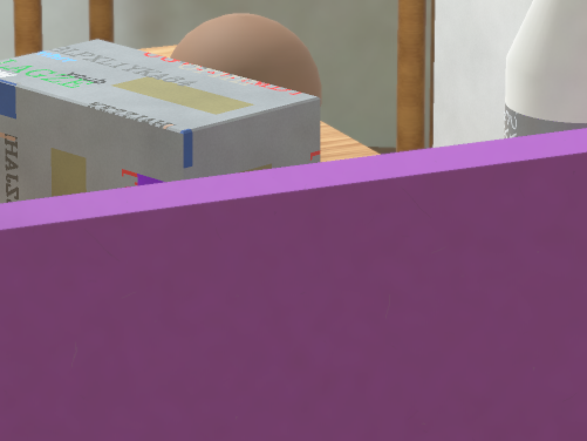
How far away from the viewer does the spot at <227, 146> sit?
1135 millimetres

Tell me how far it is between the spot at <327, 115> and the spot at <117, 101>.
2498 millimetres

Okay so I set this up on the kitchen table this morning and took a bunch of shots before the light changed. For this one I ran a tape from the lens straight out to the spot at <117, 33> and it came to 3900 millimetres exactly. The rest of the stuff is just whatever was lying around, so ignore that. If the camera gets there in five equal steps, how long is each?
780 millimetres

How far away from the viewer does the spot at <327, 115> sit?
3896 millimetres

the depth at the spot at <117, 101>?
1234 millimetres

